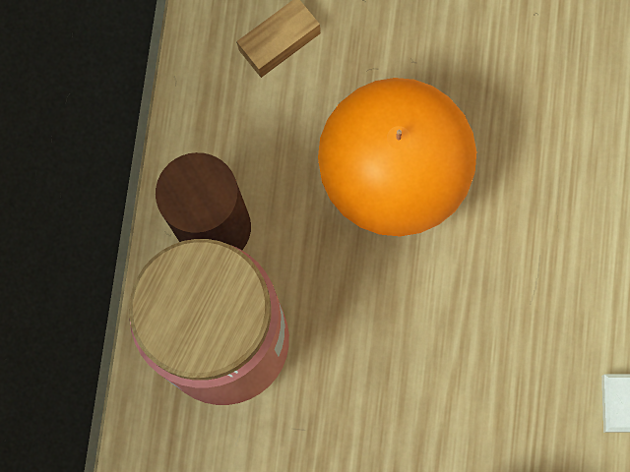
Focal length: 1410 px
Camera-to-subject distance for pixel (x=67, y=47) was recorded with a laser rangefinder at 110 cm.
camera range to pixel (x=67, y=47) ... 110 cm
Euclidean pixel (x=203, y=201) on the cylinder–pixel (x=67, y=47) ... 54 cm
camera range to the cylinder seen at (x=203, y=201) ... 59 cm
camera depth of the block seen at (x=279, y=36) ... 67 cm
